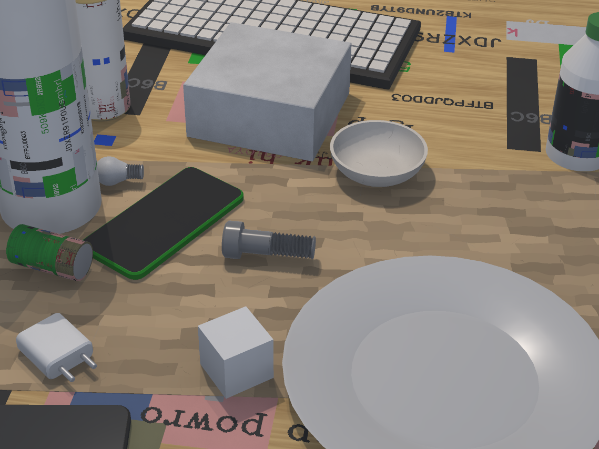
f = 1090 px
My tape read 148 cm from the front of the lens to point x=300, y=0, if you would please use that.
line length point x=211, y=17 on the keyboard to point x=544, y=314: 65.5 cm.
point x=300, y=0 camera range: 148 cm.
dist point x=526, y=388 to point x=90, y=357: 38.9 cm.
